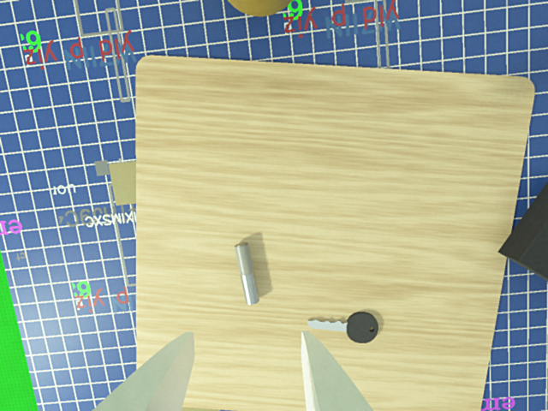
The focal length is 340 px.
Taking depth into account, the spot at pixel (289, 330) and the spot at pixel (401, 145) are 16cm apart.
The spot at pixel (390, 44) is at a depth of 23cm.
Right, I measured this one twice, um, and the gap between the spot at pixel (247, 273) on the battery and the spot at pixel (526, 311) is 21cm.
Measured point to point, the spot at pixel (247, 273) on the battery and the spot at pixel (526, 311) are 21cm apart.
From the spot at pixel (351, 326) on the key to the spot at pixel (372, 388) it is 6cm.
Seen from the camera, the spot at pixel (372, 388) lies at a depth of 26cm.
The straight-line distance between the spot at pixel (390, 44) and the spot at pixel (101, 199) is 23cm.
